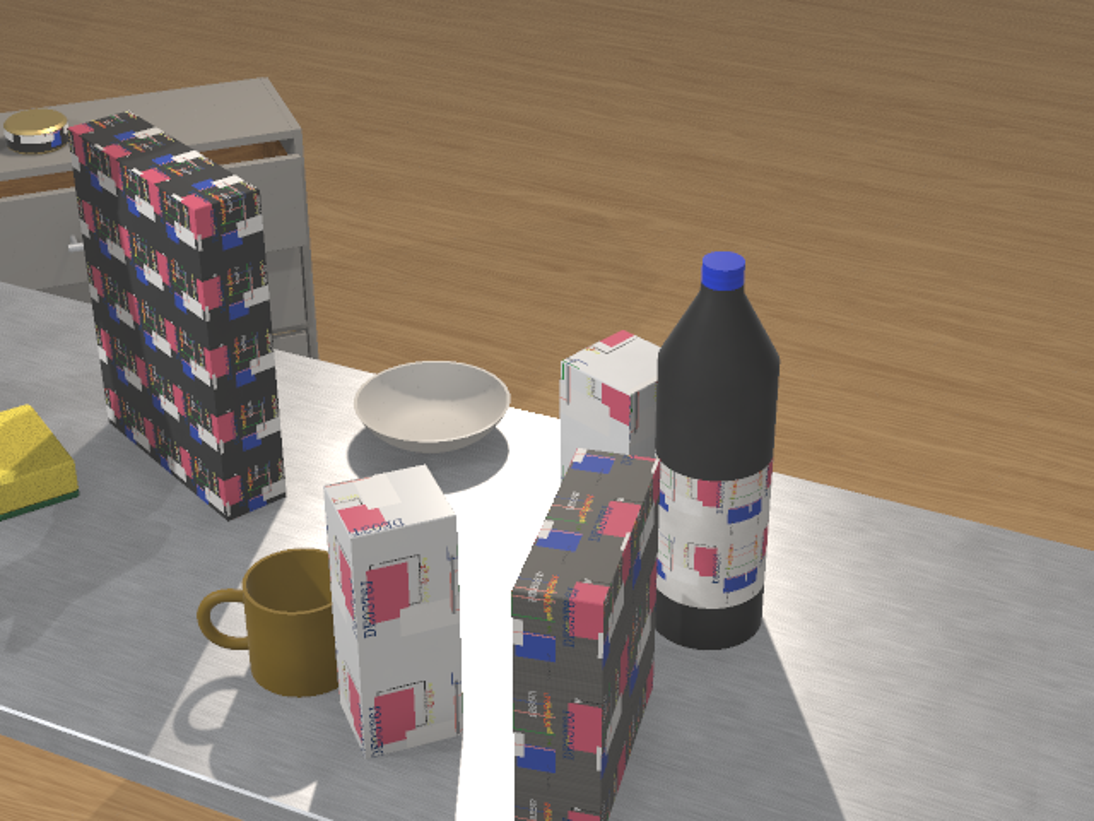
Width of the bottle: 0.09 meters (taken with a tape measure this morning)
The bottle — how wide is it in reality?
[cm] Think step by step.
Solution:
Real span ≈ 9.0 cm (as stated)
So the width is 9.0 cm.
